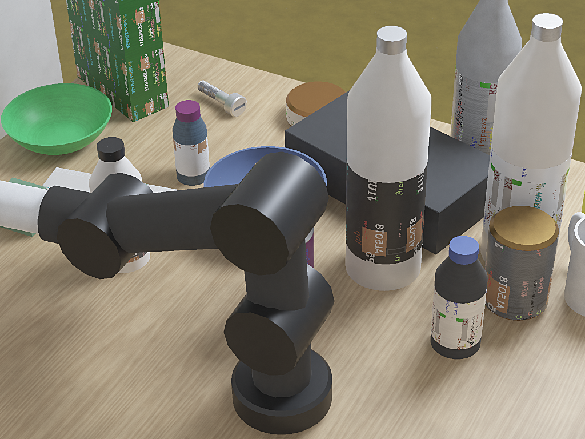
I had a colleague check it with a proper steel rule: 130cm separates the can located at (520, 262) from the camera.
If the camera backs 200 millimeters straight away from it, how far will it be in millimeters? 1500
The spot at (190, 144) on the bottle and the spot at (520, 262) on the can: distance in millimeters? 440
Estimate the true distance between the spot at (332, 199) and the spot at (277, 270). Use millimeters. 436
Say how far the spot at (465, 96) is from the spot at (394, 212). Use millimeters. 227
